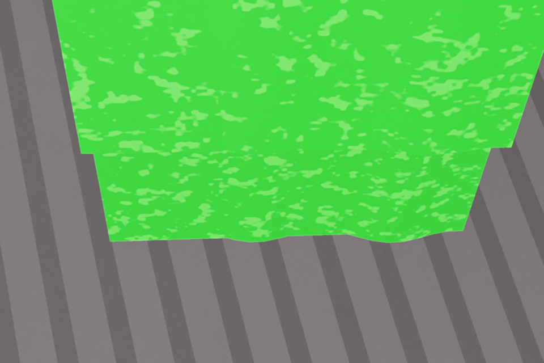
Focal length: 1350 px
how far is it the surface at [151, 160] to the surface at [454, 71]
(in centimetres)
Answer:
It comes to 14.7 cm.
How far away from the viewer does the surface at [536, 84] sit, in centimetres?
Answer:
Depth: 86.6 cm.
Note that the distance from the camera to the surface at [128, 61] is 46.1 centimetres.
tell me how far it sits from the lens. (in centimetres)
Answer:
That's given as 46.1 cm.
